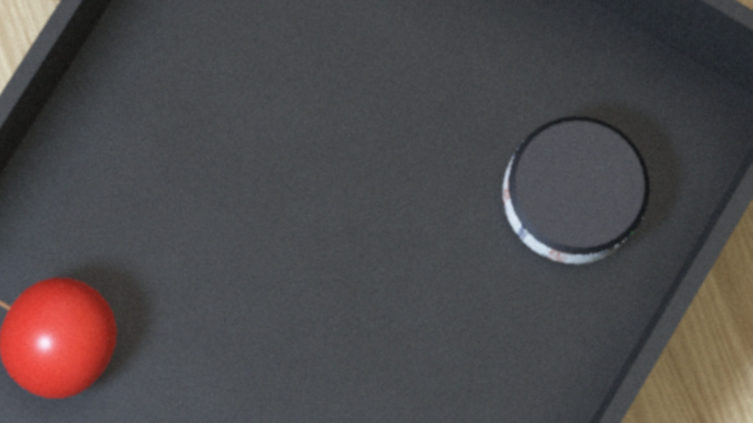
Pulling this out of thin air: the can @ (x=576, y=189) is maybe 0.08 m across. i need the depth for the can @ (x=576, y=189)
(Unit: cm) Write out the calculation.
Actual span ≈ 8.3 cm
Edge pixels: (518, 150), (635, 228)
Apparent span = √((635 − 518)² + (228 − 150)²) = 141 px
Focal length ≈ 3820 px
Distance from the camera = focal length × actual span ÷ apparent span = 3820 × 8.3 ÷ 141 = 224.9 cm
